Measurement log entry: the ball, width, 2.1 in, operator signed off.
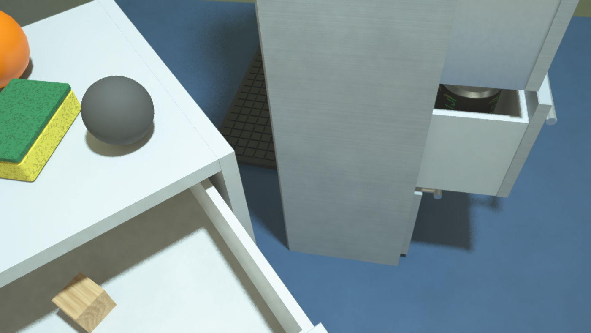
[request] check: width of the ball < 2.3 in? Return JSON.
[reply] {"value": true}
